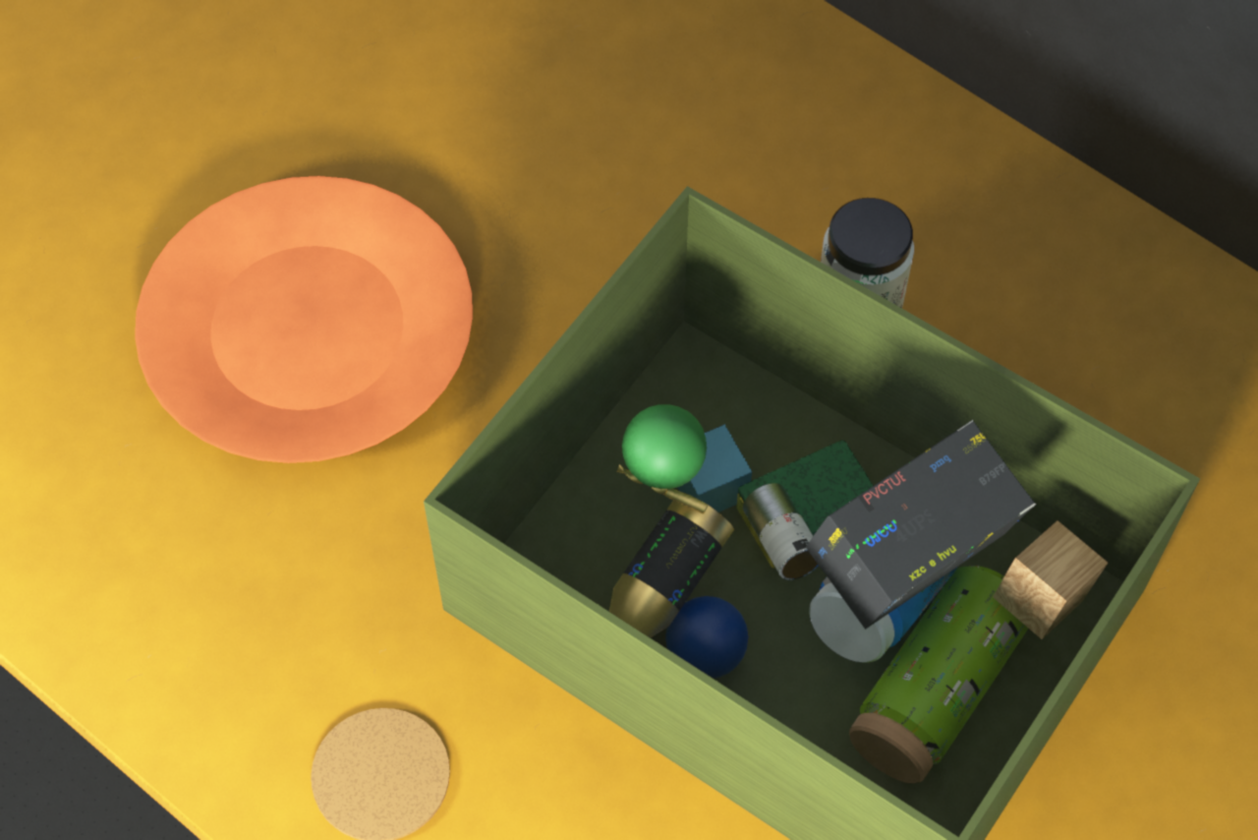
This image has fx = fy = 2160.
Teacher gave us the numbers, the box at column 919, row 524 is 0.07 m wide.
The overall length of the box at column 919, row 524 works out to 0.14 m.
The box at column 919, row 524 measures 0.07 m across.
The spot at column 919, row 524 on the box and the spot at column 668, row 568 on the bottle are 0.18 m apart.
